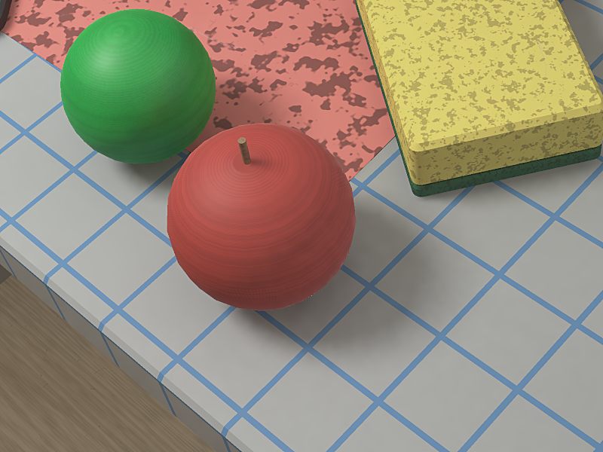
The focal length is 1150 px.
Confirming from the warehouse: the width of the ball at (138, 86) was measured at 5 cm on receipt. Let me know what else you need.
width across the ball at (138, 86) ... 5 cm.
